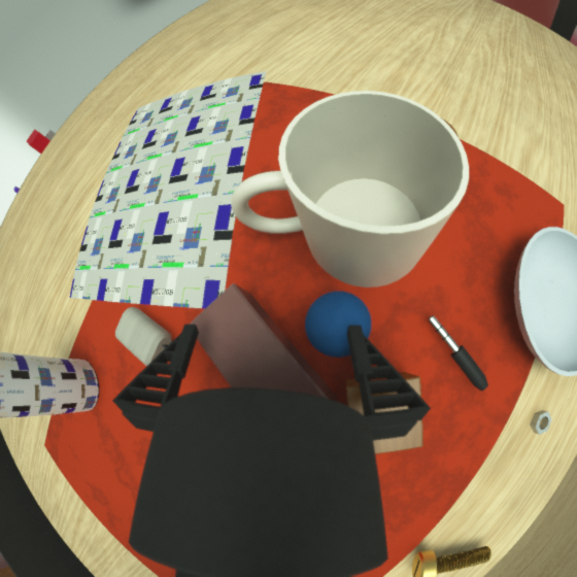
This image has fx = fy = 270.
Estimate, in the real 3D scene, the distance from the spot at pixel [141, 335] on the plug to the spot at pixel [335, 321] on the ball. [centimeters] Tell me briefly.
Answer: ~14.4 cm
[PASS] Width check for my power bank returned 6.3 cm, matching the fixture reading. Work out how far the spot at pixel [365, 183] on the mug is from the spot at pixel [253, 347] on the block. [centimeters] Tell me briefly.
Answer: Around 14.6 cm, point to point.
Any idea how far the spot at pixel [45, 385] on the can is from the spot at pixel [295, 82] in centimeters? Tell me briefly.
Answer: Estimated: 38.5 cm.
